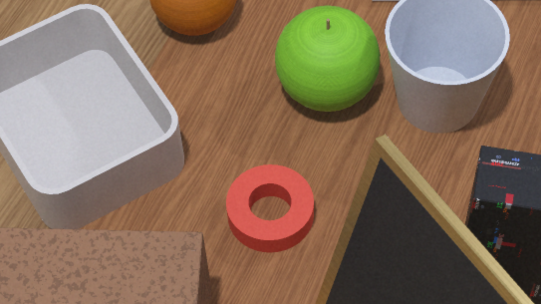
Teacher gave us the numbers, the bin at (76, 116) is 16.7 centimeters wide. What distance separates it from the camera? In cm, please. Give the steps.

Physical size ≈ 16.7 cm (your figure)
Opposite edges: (2, 153), (150, 76)
Size in the image = √((150 - 2)² + (153 - 76)²) = 167 px
Focal length ≈ 1300 px
Distance from the camera = focal length · physical size / size in the image = 1300 · 16.7 / 167 = 130.0 cm
